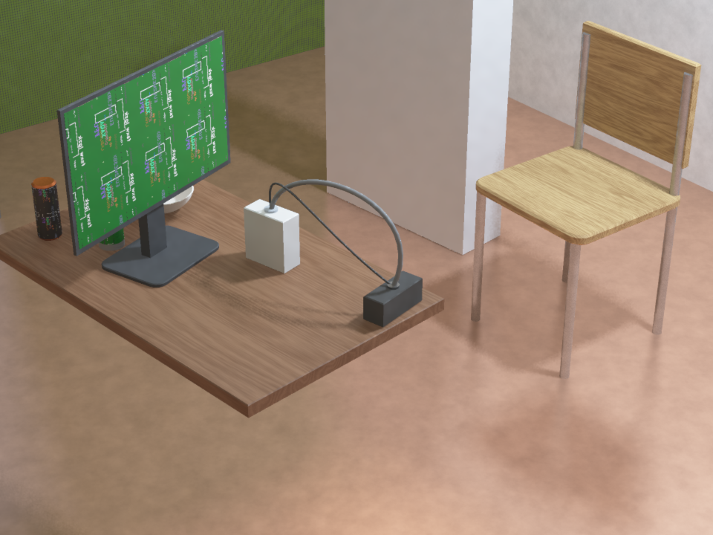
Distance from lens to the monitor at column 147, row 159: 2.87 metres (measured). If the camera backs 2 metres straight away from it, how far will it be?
That comes to 4.87 metres.
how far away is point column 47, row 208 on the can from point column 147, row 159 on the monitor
The distance from point column 147, row 159 on the monitor to point column 47, row 208 on the can is 0.3 metres.
